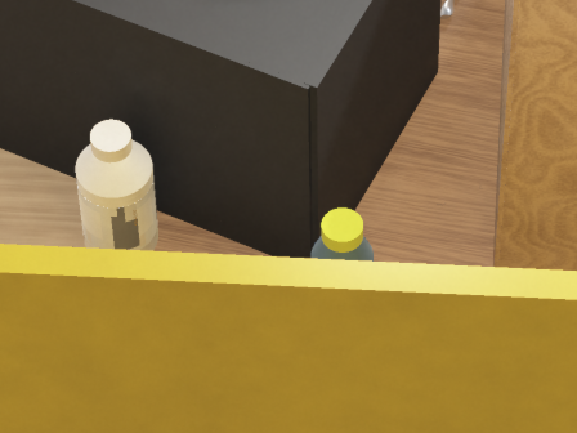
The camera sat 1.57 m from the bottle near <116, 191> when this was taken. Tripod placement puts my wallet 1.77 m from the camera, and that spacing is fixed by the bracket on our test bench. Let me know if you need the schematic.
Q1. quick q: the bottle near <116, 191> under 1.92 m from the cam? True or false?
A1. True.

